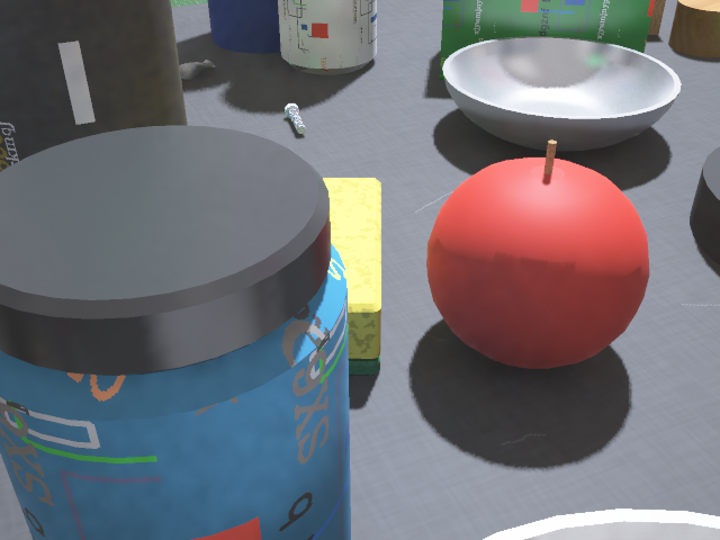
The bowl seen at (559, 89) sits 45 cm from the camera.
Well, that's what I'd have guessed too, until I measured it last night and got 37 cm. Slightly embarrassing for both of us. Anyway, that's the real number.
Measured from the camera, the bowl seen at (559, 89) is 37 cm away.
